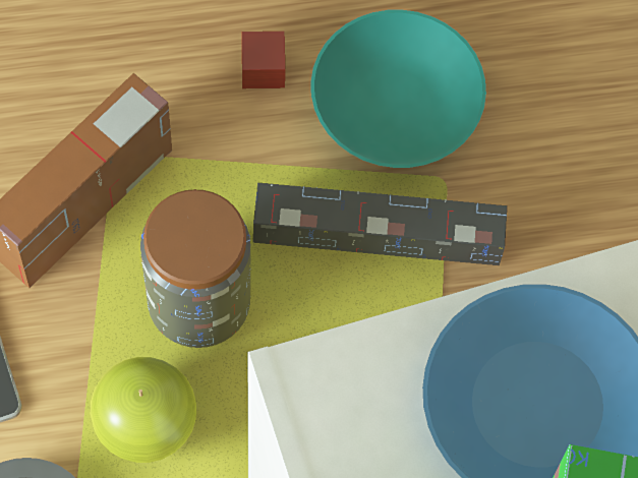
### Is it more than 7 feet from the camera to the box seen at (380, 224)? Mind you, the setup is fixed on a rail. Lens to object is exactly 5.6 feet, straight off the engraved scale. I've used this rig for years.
No.

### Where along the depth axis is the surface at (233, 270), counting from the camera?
5.2 feet.

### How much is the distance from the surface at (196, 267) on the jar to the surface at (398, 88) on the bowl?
1 foot.

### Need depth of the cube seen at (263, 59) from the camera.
5.8 feet.

